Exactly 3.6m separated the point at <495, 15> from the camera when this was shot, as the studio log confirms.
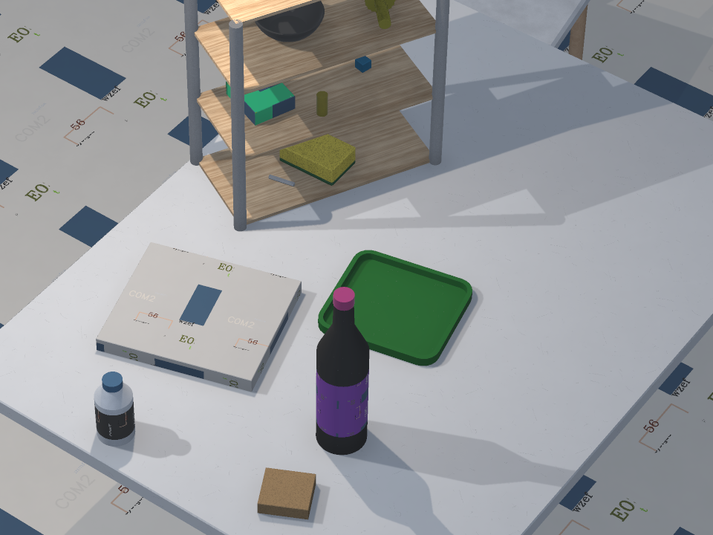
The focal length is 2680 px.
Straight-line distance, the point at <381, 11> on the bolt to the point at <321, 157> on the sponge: 0.21m.
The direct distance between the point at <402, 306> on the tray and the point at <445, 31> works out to 0.31m.
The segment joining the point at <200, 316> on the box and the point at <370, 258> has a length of 0.22m.
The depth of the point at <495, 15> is 3.6m.
